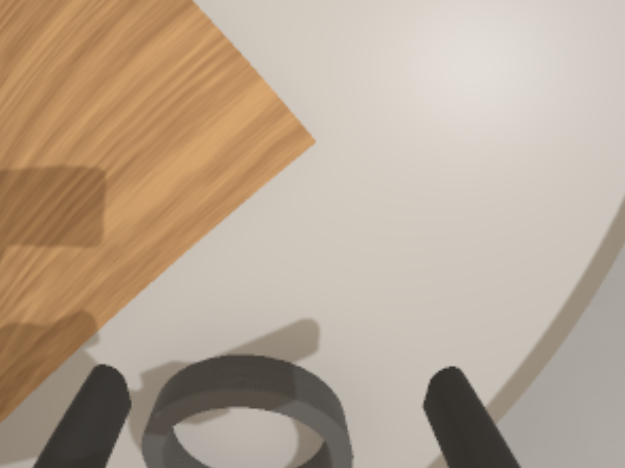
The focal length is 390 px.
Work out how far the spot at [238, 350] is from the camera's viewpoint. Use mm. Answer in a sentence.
I'd say 157 millimetres.
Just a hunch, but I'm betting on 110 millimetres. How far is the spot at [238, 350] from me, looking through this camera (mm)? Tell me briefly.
Around 157 millimetres.
